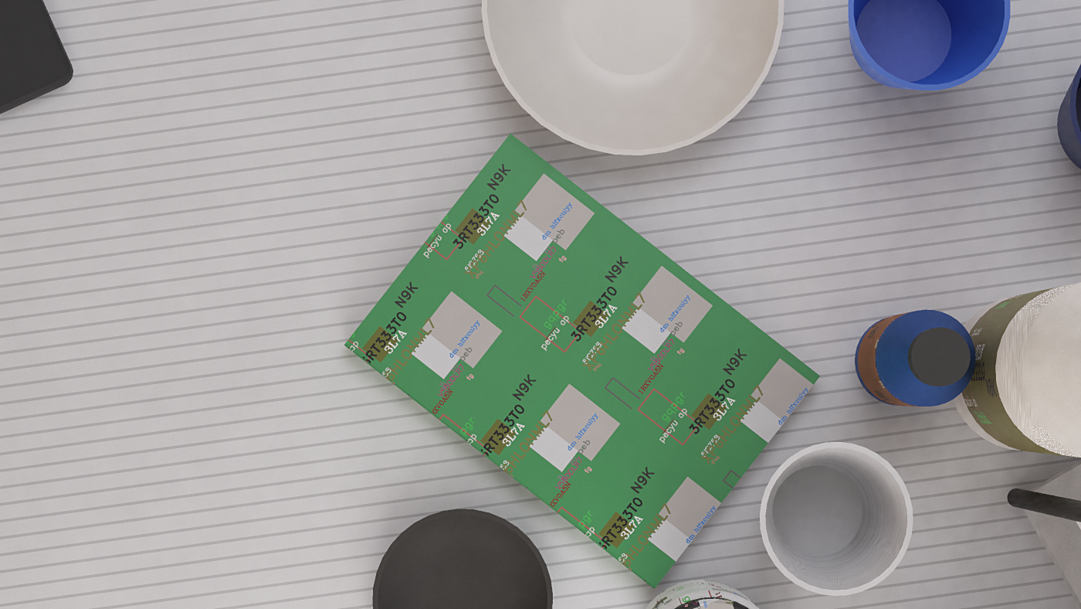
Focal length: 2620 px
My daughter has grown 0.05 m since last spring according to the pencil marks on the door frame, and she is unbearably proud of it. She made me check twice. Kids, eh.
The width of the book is 0.15 m.
